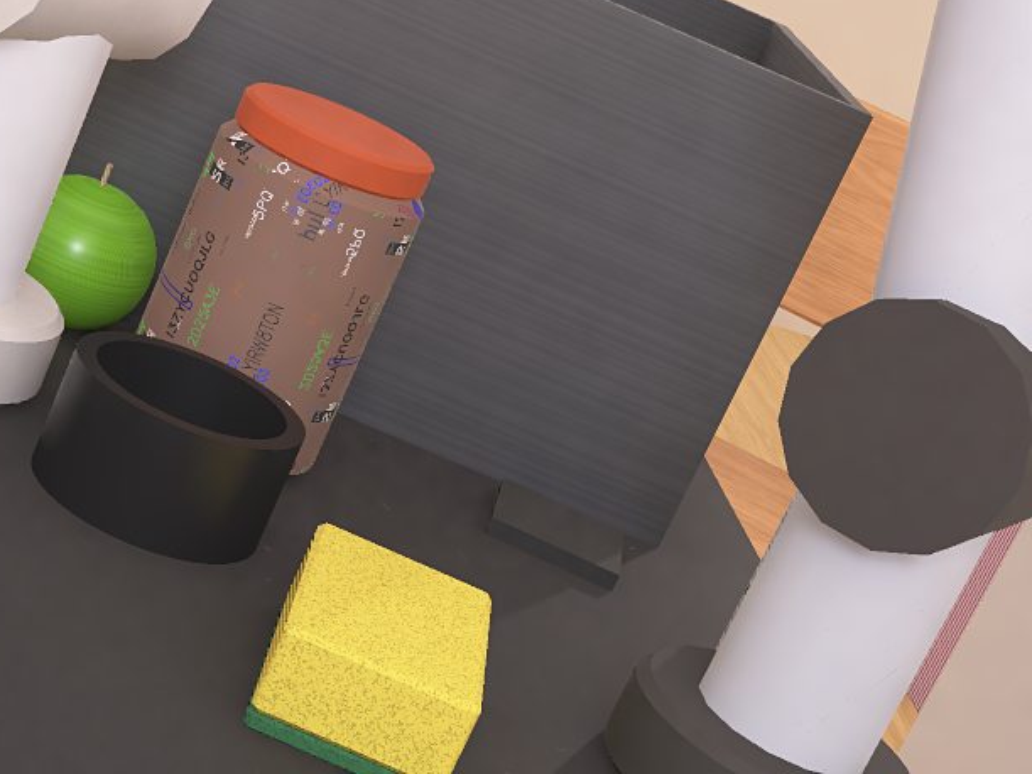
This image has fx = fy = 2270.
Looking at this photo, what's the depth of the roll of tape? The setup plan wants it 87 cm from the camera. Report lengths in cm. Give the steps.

Actual size ≈ 8.9 cm
Edge pixels: (54, 401), (278, 496)
Apparent size = sqrt((278 - 54)^2 + (496 - 401)^2) = 243 px
Depth = focal length * actual size / apparent size = 2270 * 8.9 / 243 = 83.1 cm
